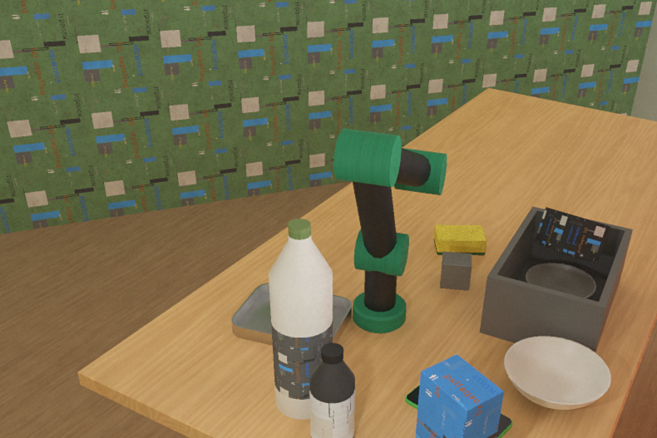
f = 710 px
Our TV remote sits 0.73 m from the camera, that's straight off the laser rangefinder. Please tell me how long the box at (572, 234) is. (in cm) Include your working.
Depth ≈ 134.3 cm
Endpoints: (540, 225), (603, 245)
Apparent size = √((603 − 540)² + (245 − 225)²) = 66 px
Physical size = depth × apparent size / focal length = 134.3 × 66 / 710 = 12.5 cm
